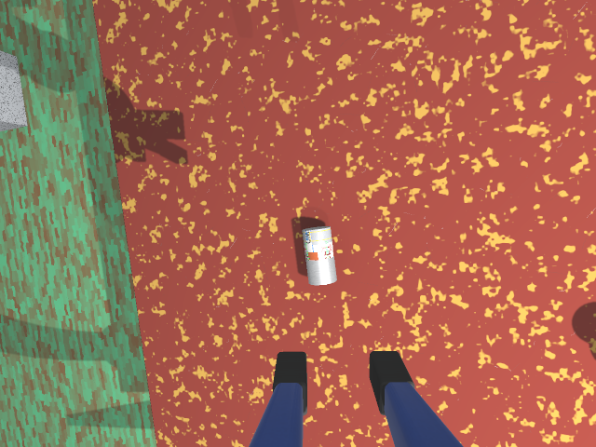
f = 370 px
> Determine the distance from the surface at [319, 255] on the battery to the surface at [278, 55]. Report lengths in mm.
about 189 mm
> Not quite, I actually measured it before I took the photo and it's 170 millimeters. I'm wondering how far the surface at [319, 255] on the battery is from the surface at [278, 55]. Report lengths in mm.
170 mm
